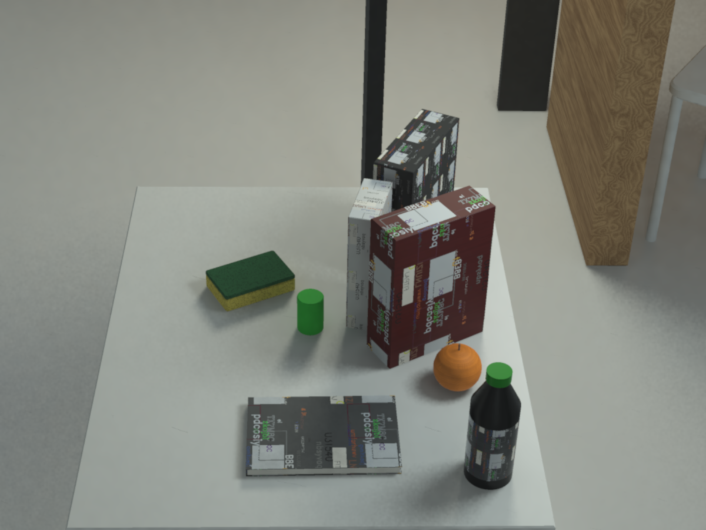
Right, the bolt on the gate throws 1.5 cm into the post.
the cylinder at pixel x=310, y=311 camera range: 174 cm
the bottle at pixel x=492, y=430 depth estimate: 148 cm
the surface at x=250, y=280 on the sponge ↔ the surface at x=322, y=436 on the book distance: 32 cm
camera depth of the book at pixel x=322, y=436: 159 cm
